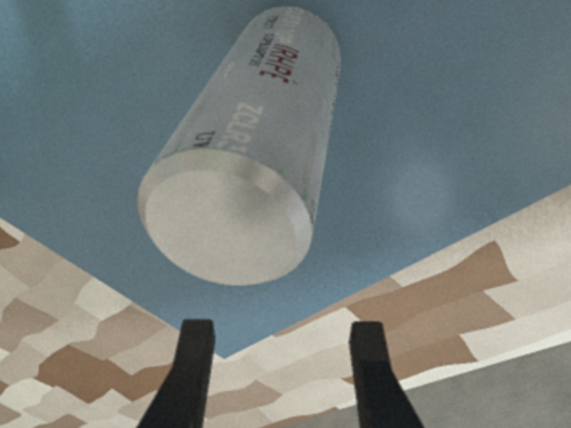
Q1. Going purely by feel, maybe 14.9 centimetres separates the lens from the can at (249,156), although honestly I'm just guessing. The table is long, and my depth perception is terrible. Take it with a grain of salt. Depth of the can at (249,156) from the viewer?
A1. Approx. 11.7 centimetres.

